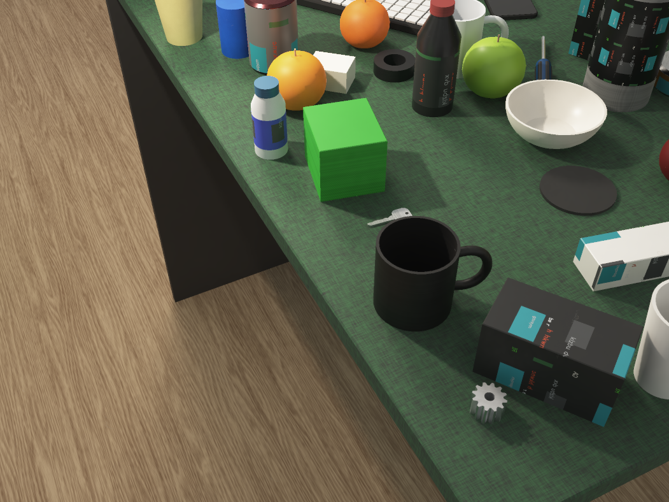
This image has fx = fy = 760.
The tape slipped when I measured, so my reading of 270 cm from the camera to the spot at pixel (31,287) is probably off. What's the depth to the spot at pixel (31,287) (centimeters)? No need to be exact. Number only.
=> 203
